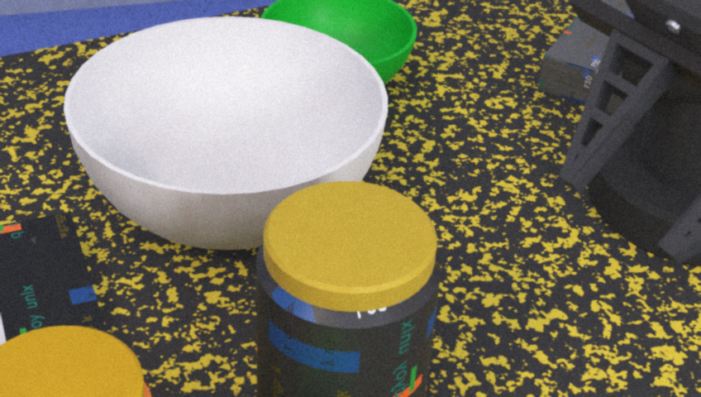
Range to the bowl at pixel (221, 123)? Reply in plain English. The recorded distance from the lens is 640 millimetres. That's 640 millimetres.
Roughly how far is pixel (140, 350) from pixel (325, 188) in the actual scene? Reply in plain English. Straight line: 127 millimetres.
